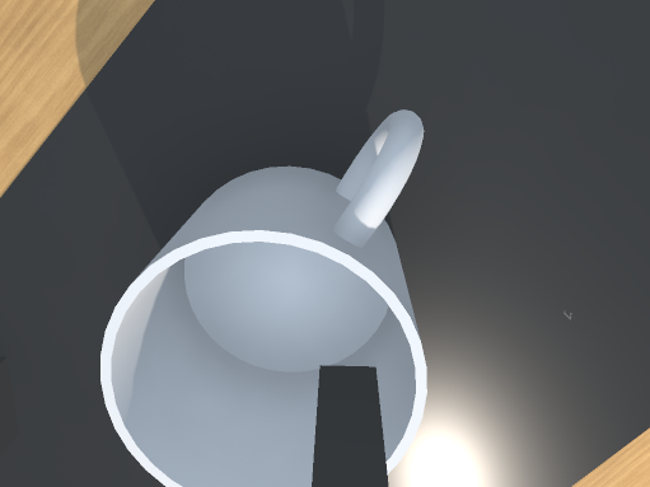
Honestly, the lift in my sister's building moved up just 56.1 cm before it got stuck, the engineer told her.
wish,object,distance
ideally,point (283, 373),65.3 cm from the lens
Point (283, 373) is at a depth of 25.2 cm.
